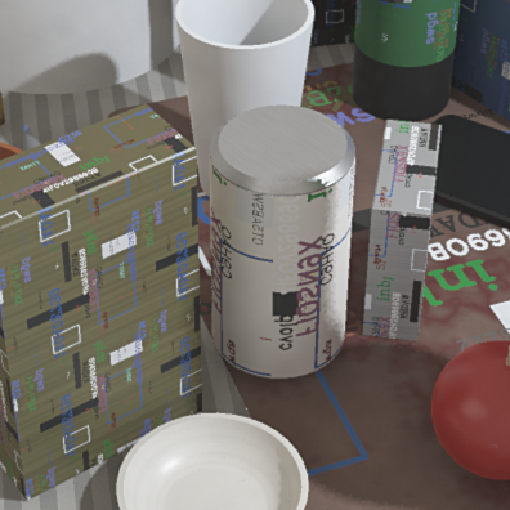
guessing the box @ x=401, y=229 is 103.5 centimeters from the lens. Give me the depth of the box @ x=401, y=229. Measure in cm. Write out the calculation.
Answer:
Actual size ≈ 2.7 cm
Opposite edges: (371, 226), (429, 233)
Size in the image = √((429 − 371)² + (233 − 226)²) = 58 px
Focal length ≈ 1470 px
Distance = focal length × actual size / size in the image = 1470 × 2.7 / 58 = 68.4 cm
